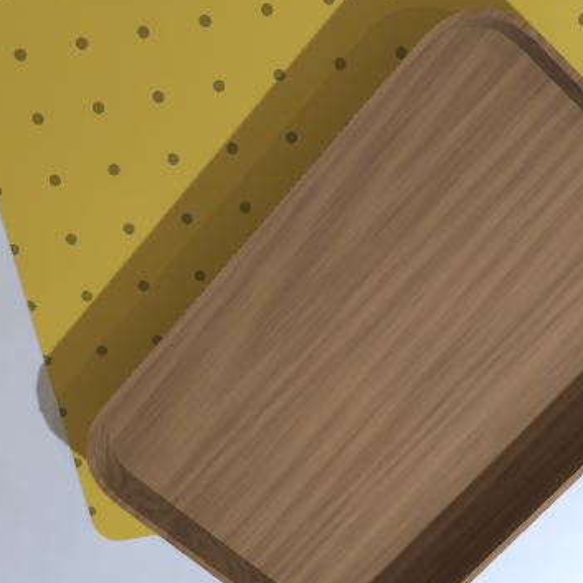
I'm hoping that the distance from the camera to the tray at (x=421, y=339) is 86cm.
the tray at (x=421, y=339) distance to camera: 28.9cm
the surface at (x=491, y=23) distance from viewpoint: 25.5cm
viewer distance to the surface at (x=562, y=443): 29.5cm
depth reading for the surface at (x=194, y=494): 30.8cm
